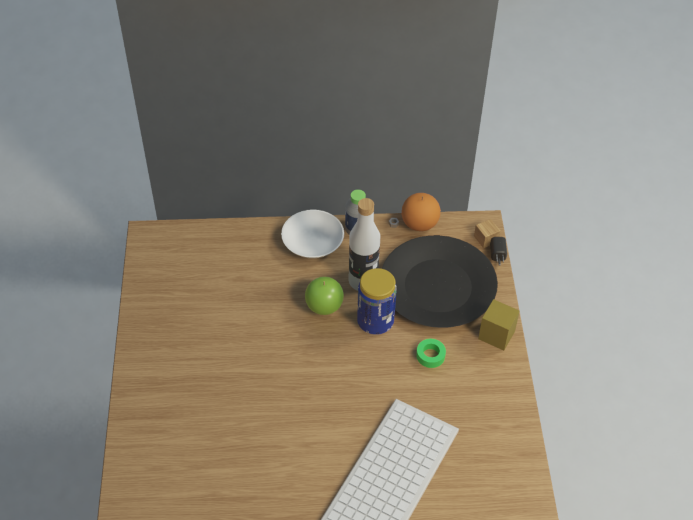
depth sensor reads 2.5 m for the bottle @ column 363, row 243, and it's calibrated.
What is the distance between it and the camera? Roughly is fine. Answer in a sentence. Seen from the camera, the bottle @ column 363, row 243 lies at a depth of 2.5 m.
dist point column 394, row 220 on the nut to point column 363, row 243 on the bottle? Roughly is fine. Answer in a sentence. The 3D distance between point column 394, row 220 on the nut and point column 363, row 243 on the bottle comes to 0.3 m.
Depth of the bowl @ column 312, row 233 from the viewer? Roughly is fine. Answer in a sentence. The camera is separated from the bowl @ column 312, row 233 by 2.7 m.
